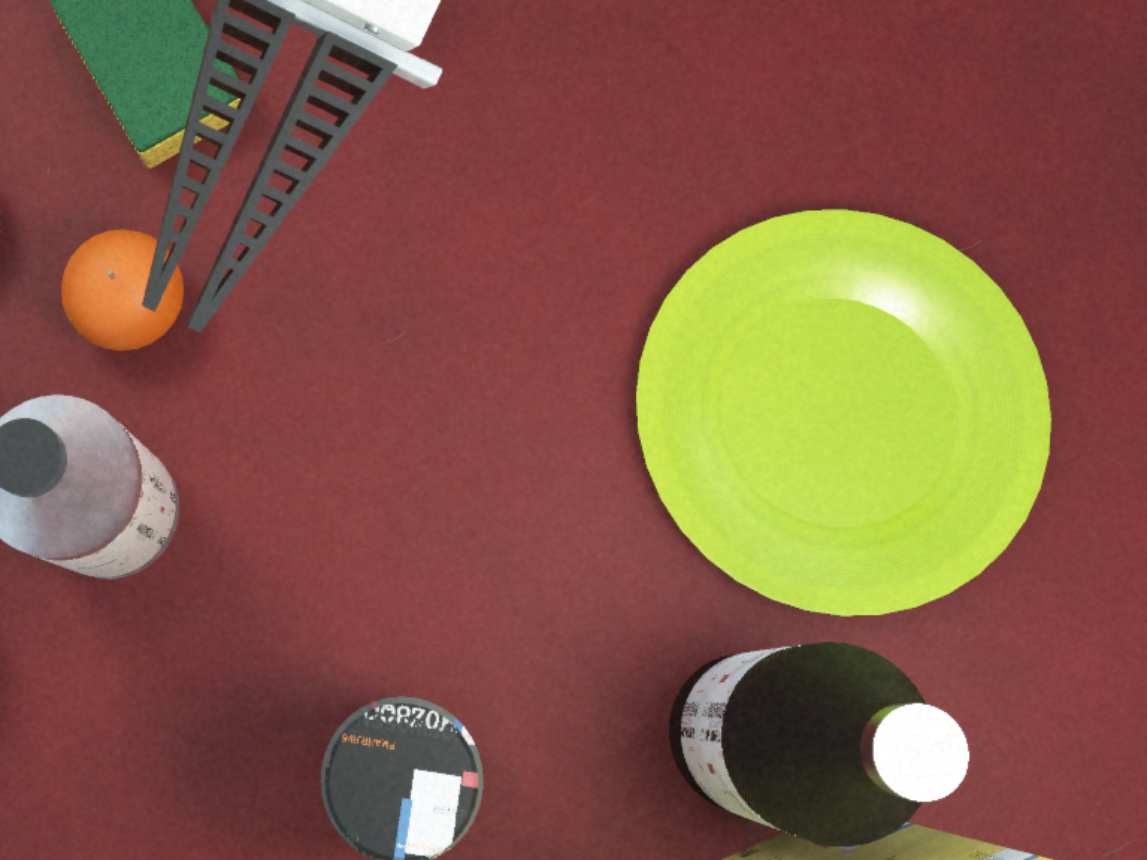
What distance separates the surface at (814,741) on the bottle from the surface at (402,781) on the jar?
17.5cm

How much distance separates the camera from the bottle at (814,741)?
62.6cm

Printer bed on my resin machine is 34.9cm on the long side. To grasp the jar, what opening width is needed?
6.6cm

